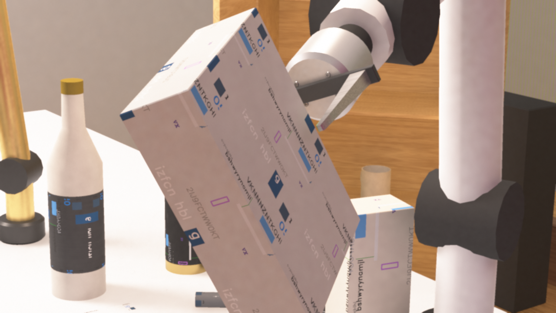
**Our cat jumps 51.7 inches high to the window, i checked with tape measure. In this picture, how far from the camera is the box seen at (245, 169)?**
31.7 inches

